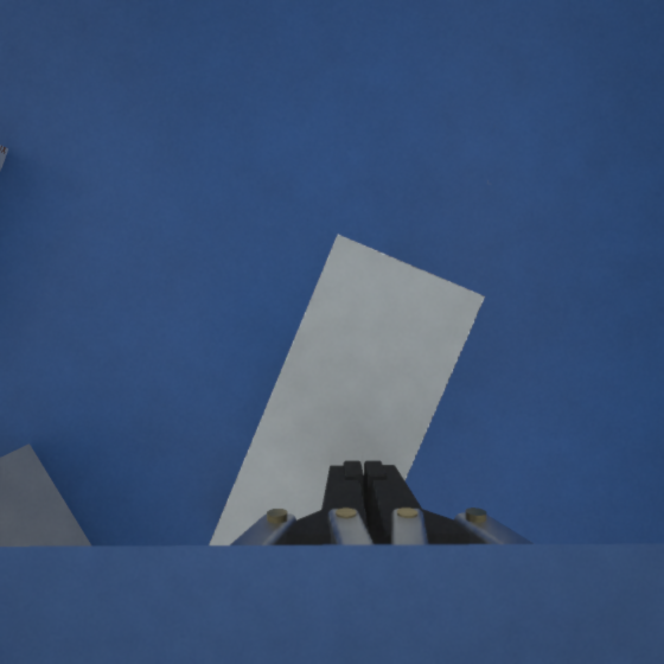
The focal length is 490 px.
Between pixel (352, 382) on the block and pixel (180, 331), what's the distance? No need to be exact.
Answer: 8 centimeters
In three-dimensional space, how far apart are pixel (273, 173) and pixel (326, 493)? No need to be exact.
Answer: 13 centimeters
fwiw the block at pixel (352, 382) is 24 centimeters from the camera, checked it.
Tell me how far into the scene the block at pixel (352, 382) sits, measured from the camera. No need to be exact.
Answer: 24 centimeters
